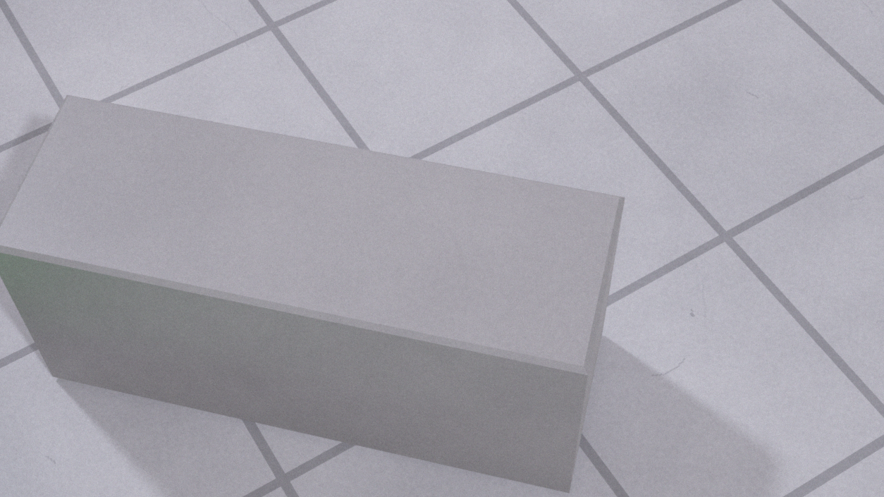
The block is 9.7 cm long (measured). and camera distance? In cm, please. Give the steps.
Actual size ≈ 9.7 cm (as stated)
Edge pixels: (0, 222), (599, 345)
Size in pixels = √((599 − 0)² + (345 − 222)²) = 611 px
Focal length ≈ 1350 px
Depth = focal length × actual size ÷ size in pixels = 1350 × 9.7 ÷ 611 = 21.4 cm
